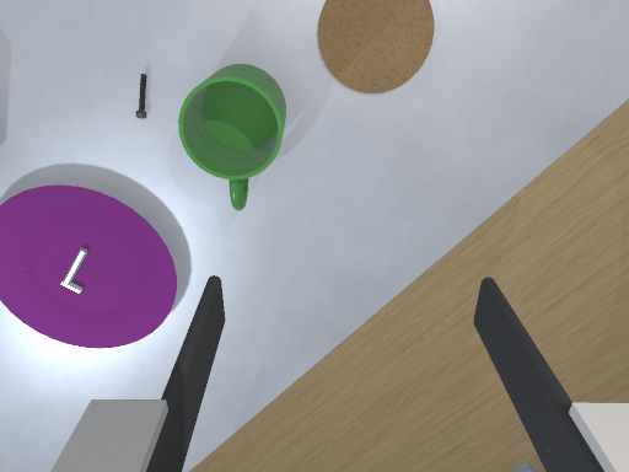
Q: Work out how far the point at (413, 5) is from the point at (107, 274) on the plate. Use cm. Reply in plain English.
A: 37cm
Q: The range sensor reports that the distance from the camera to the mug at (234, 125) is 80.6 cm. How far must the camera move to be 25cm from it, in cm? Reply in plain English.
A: It works out to 55.6cm.
